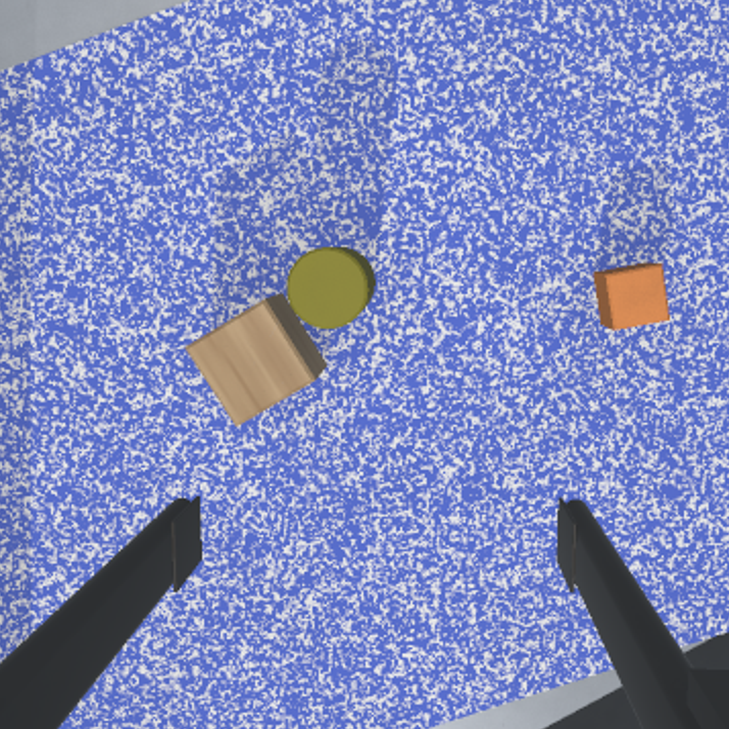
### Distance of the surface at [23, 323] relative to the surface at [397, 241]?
174 mm

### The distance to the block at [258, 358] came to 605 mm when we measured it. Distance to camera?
605 mm

